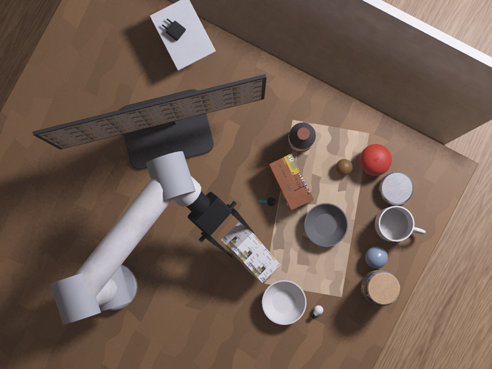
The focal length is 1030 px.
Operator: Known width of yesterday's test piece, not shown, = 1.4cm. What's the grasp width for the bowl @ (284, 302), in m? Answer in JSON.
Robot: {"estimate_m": 0.11}
